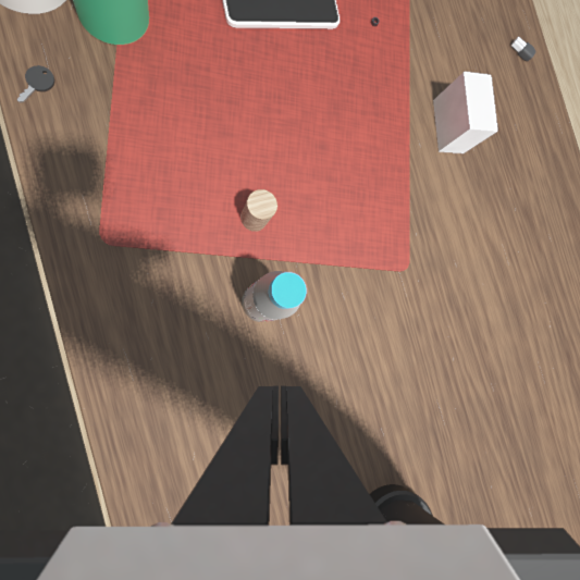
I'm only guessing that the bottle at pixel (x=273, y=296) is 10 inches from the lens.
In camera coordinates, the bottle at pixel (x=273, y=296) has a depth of 12.9 inches.
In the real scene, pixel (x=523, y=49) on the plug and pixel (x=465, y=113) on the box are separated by 8.1 inches, point to point.
